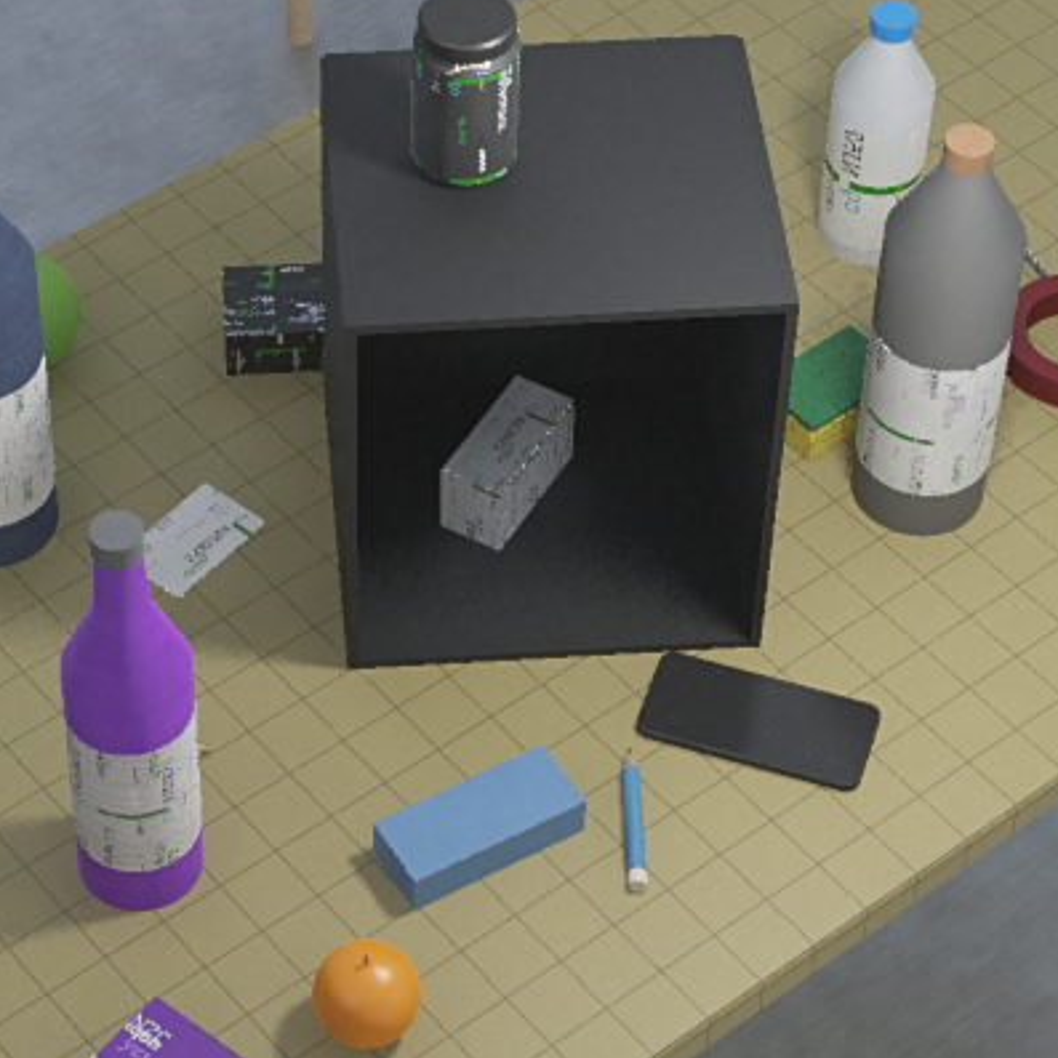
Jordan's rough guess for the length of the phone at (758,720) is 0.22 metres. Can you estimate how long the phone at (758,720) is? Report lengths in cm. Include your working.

Depth ≈ 231.2 cm
Endpoints: (647, 691), (868, 750)
Apparent span = √((868 - 647)² + (750 - 691)²) = 229 px
Focal length ≈ 3710 px
True span = depth × apparent span / focal length = 231.2 × 229 / 3710 = 14.3 cm
